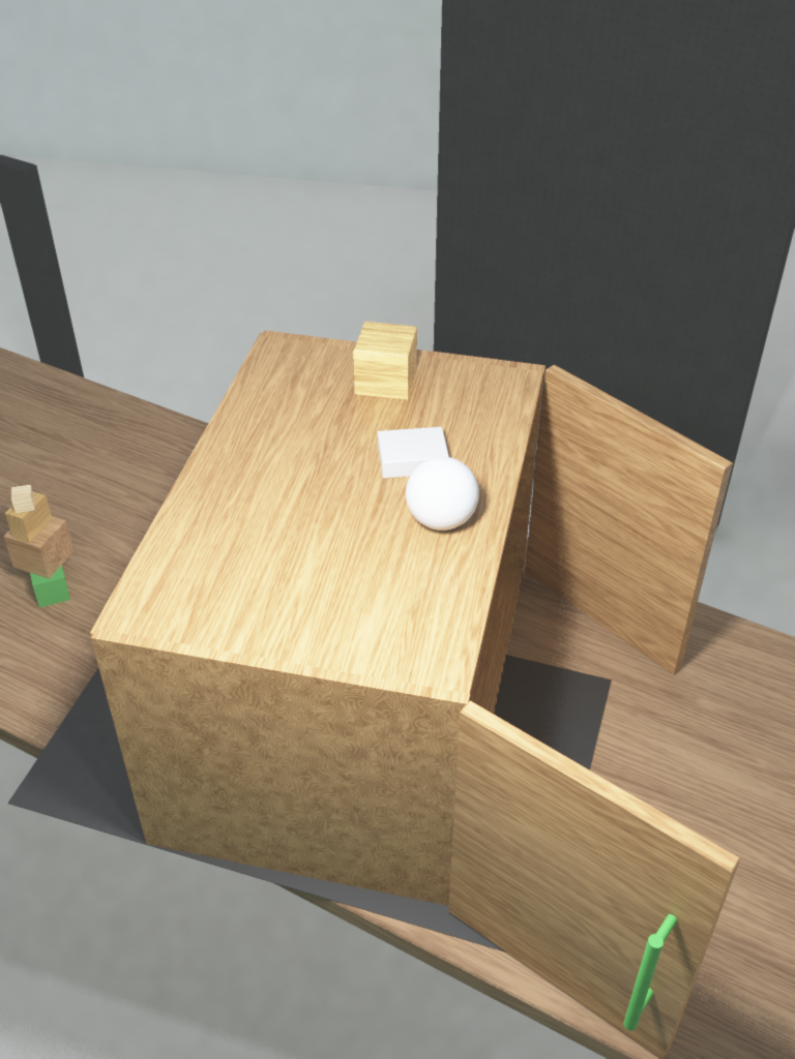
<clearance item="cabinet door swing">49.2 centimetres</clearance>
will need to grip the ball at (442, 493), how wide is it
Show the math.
Depth ≈ 103.5 cm
Edges: (406, 493), (478, 493)
Size in pixels = 478 - 406 = 72 px
Focal length ≈ 1160 px
Physical size = depth * size in pixels / focal length = 103.5 * 72 / 1160 = 6.4 cm
